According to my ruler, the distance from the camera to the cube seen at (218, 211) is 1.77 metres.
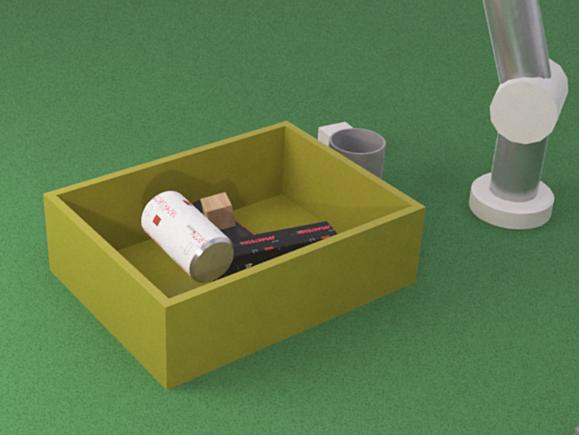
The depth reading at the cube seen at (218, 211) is 1.77 metres.
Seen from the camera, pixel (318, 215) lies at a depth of 1.95 metres.
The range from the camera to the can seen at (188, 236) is 1.59 metres.
